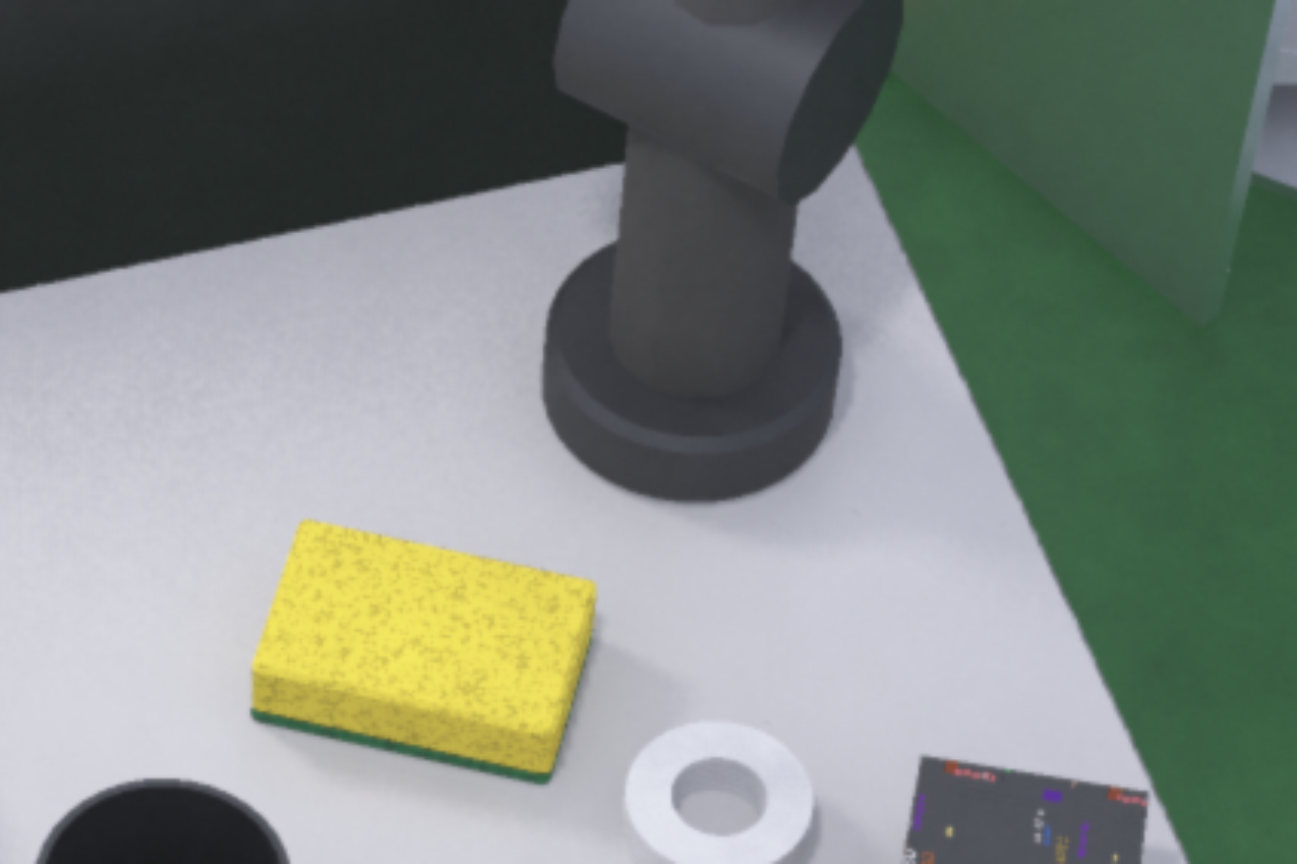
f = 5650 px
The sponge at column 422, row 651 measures 0.07 meters across.
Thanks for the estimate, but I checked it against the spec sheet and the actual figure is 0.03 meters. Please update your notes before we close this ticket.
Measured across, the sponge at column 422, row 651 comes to 0.03 meters.
